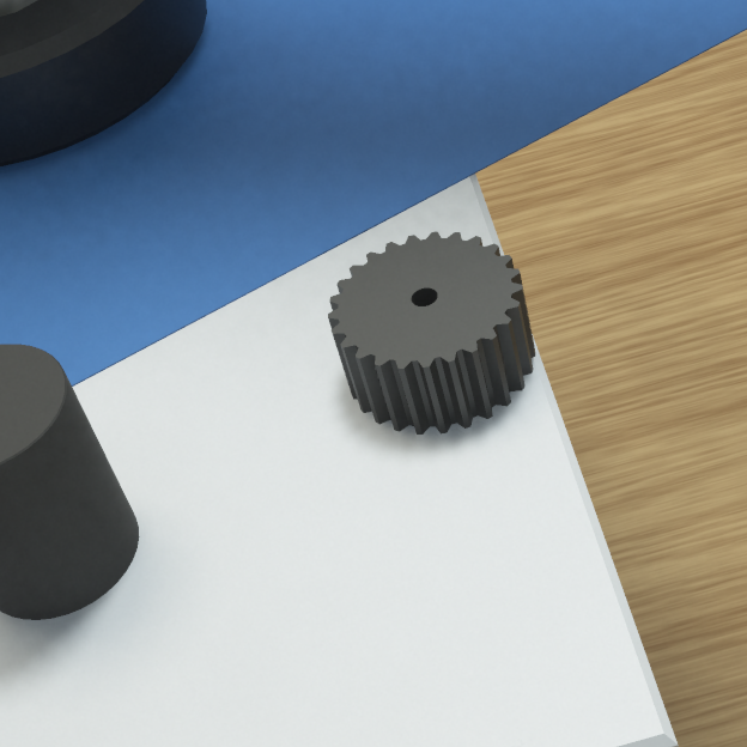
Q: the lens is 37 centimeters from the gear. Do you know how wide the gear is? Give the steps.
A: Distance from the camera: about 37.0 cm (your figure)
Edges: (339, 355), (527, 310)
Size in pixels = sqrt((527 - 339)^2 + (355 - 310)^2) = 193 px
Focal length: about 1630 px
Real size = distance from the camera * size in pixels / focal length = 37.0 * 193 / 1630 = 4.4 cm
